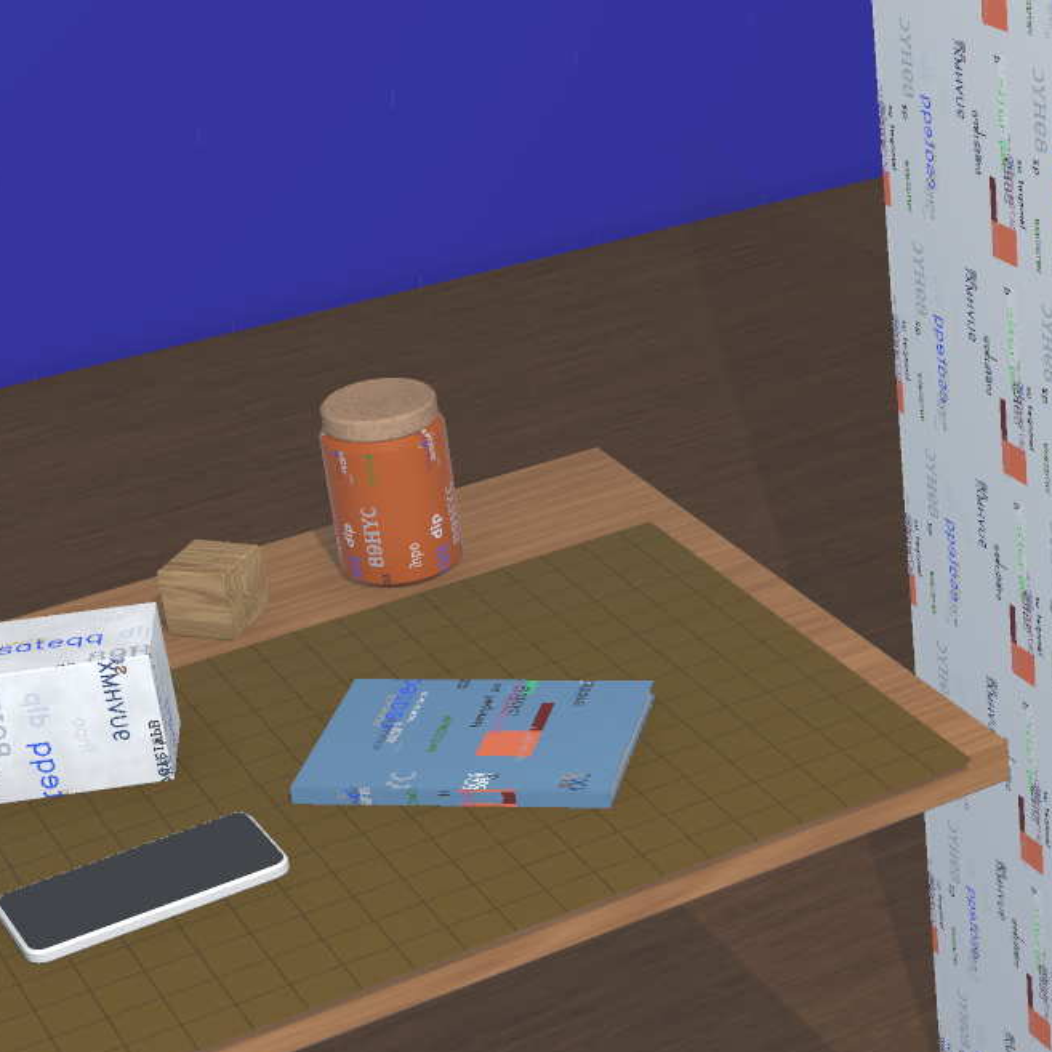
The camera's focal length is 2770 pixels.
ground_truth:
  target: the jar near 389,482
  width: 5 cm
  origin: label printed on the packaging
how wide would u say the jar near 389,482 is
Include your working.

True span ≈ 5.0 cm, as given
So the width is 5.0 cm.
